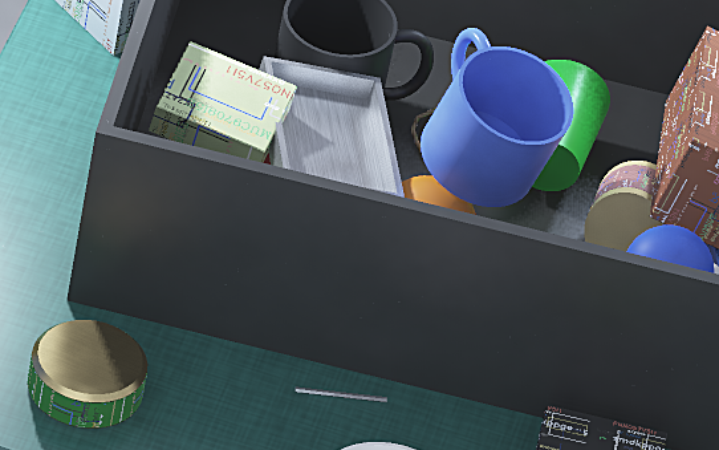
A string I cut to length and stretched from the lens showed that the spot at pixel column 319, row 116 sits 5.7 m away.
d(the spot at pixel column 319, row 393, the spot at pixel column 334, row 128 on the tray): 0.3 m
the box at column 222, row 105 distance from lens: 5.6 m
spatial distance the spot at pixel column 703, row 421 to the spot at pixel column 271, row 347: 0.4 m
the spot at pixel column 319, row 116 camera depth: 5.7 m
